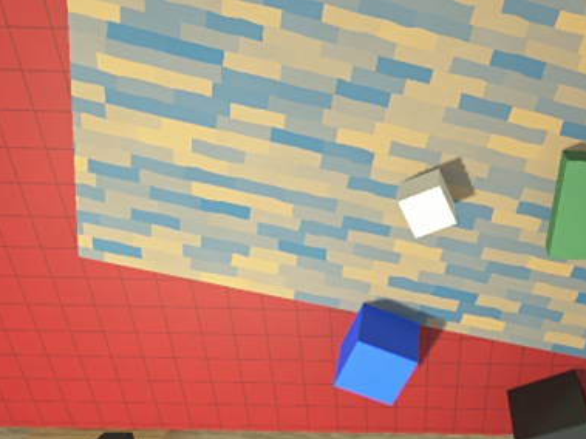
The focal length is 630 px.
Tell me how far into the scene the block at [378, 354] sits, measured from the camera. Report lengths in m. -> 0.449 m.
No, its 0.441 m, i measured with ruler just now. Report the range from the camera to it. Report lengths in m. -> 0.441 m.
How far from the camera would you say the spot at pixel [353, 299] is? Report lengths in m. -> 0.479 m.
